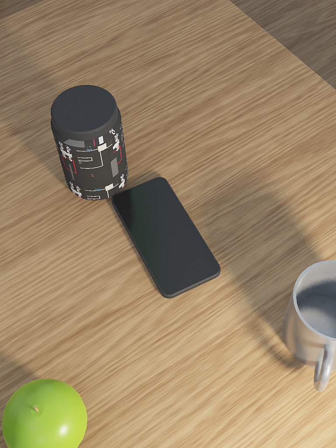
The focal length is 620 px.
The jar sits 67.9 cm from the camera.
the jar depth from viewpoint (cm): 67.9
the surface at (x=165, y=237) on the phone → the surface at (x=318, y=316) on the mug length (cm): 19.6
